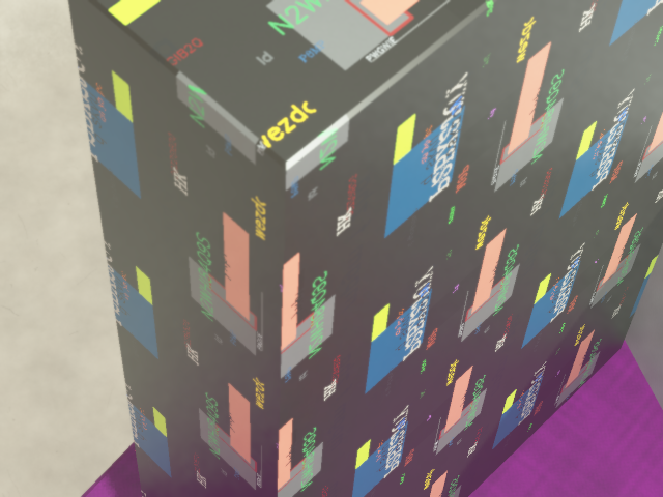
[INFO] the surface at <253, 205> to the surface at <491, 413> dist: 22.7 centimetres
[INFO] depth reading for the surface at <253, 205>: 29.5 centimetres
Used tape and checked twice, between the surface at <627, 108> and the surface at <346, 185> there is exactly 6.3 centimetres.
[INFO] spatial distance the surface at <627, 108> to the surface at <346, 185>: 6.3 centimetres
